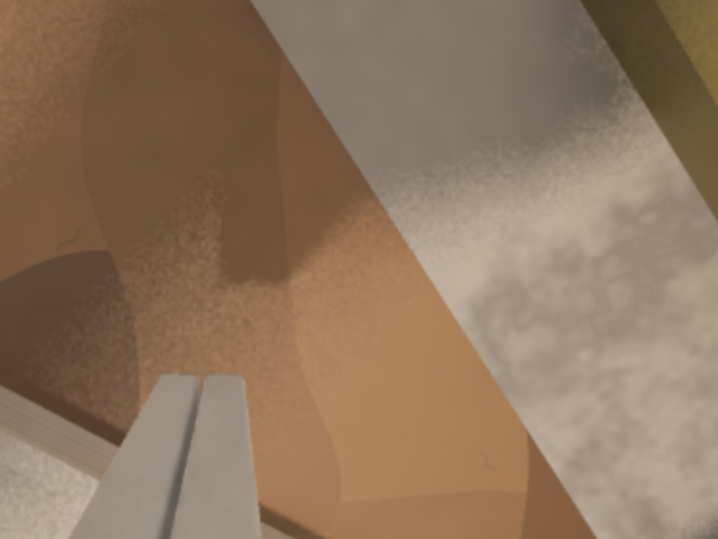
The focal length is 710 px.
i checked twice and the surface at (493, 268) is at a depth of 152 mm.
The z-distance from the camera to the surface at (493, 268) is 152 mm.
